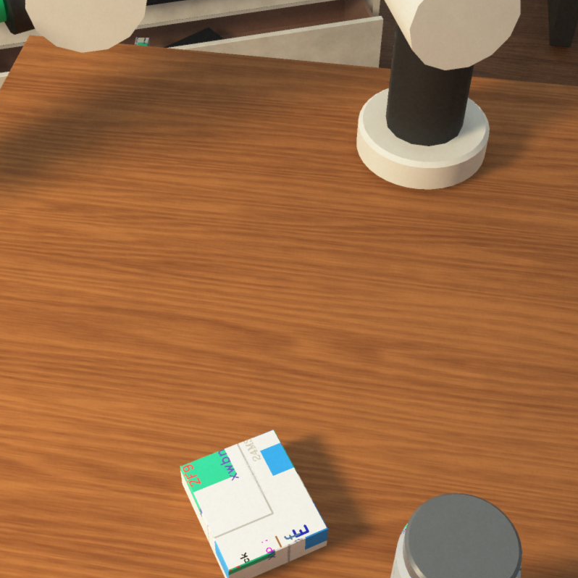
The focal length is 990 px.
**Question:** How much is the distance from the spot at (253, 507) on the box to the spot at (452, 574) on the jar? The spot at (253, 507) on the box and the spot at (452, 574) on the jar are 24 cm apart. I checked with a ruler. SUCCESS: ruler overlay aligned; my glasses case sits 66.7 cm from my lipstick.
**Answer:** 24 cm.

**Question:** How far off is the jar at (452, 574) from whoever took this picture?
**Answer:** About 64.4 cm.

